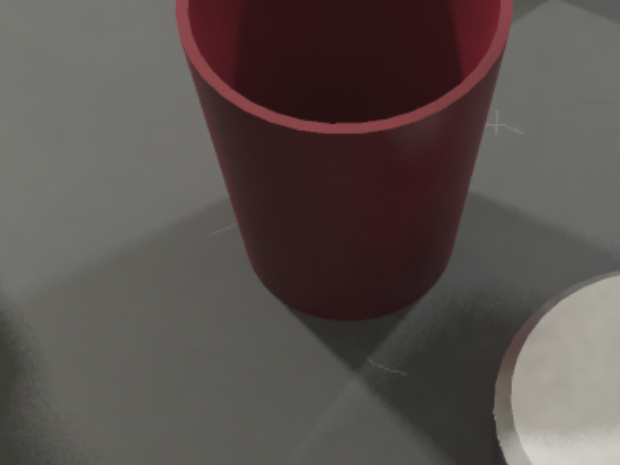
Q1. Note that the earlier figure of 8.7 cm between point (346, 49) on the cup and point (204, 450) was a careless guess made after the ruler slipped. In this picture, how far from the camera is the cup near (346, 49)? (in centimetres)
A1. Around 65.2 centimetres

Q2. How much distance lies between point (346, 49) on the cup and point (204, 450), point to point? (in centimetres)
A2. Around 11.4 centimetres

